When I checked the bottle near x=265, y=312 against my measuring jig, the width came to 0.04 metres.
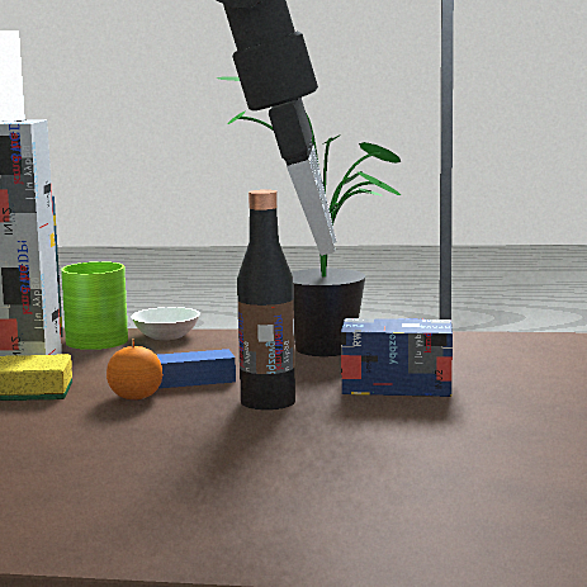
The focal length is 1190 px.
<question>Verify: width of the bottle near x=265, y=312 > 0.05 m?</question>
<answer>No.</answer>
